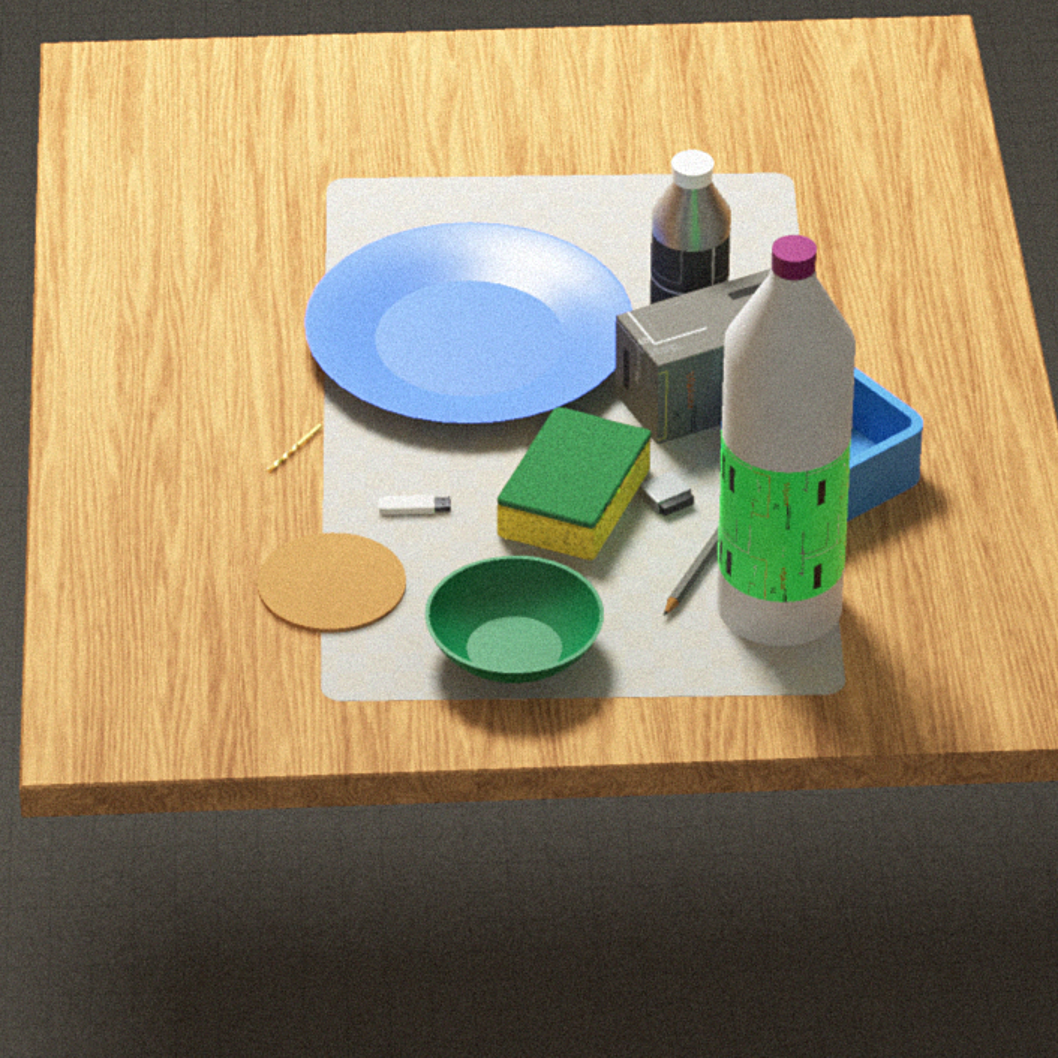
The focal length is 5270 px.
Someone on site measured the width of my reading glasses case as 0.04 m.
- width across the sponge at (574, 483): 0.08 m
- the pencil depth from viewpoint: 3.7 m
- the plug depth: 3.77 m
